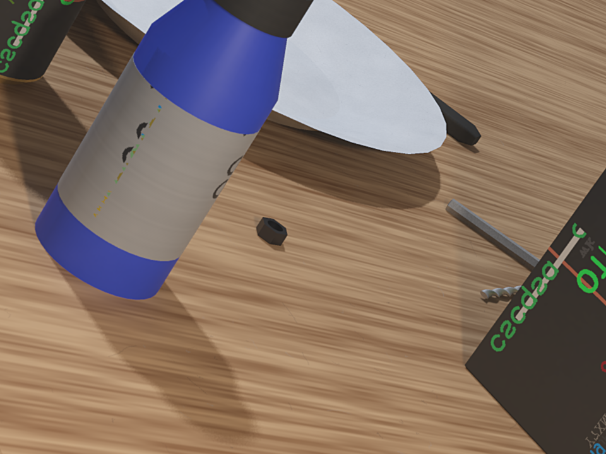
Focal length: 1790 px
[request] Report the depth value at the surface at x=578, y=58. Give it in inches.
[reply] 46.8 inches
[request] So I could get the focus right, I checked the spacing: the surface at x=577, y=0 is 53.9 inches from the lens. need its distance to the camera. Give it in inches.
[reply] 53.9 inches
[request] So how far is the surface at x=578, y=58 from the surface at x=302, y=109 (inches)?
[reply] 18.4 inches
